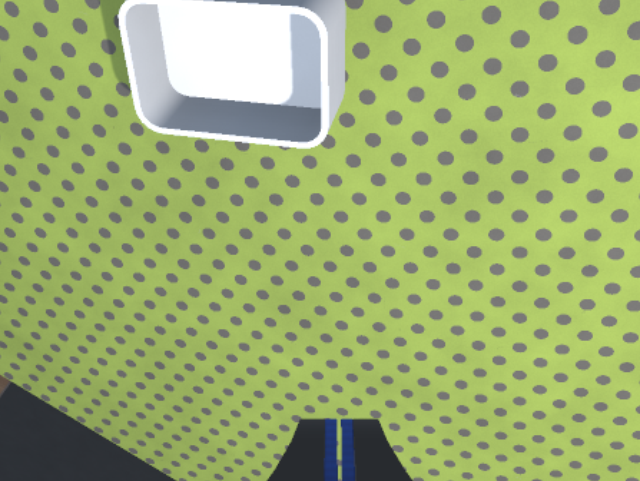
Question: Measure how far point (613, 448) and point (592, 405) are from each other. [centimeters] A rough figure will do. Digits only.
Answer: 4

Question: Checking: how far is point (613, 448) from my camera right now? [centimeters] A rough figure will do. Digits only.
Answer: 44

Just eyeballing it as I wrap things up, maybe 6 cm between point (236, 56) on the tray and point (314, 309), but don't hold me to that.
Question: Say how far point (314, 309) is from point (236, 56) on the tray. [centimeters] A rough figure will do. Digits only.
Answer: 16

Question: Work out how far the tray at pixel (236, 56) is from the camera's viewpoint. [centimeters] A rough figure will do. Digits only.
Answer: 33

